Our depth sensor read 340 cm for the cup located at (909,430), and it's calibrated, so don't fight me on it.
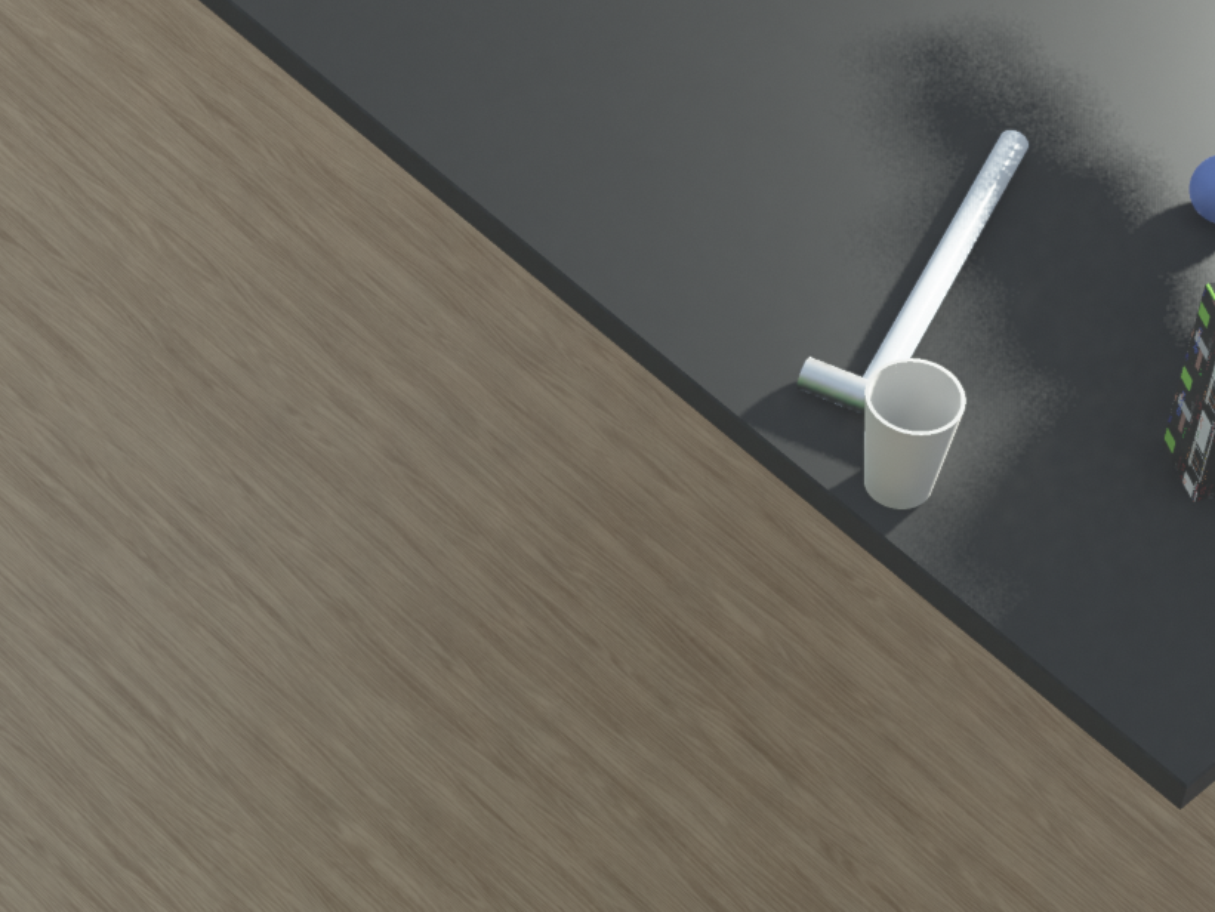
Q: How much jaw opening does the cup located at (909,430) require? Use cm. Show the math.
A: Depth ≈ 340.0 cm (from the question)
Endpoints: (865, 433), (953, 433)
Span in the image = 953 − 865 = 88 px
Focal length ≈ 4210 px
Actual span = depth × span in the image ÷ focal length = 340.0 × 88 ÷ 4210 = 7.1 cm
